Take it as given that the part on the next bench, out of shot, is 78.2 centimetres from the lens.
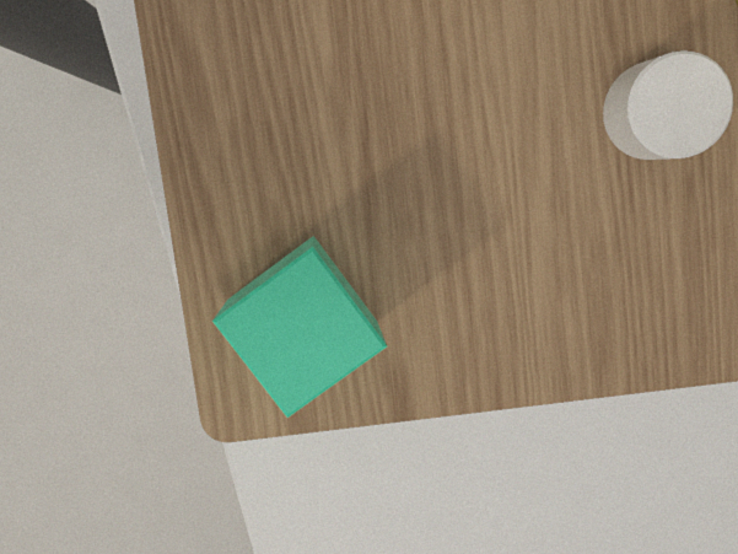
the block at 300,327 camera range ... 28.7 centimetres.
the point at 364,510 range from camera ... 35.8 centimetres.
